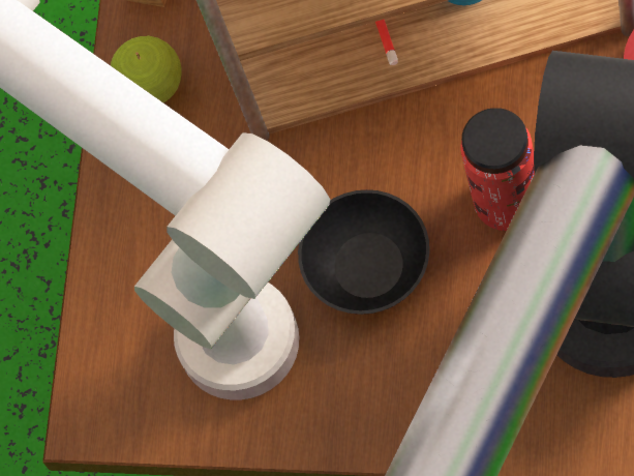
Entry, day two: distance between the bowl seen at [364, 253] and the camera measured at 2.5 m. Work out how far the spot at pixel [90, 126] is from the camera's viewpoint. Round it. Approximately 2.1 m.
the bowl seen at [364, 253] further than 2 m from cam Yes.
